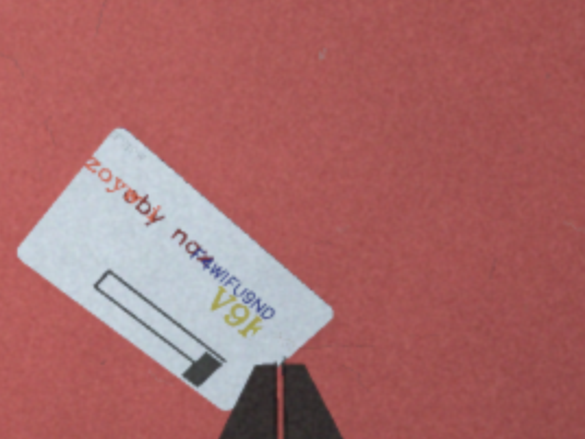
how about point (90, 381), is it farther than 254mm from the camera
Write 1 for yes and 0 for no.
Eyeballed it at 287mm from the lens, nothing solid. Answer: 0
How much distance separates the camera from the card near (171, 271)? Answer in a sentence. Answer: The card near (171, 271) is at a depth of 199mm.
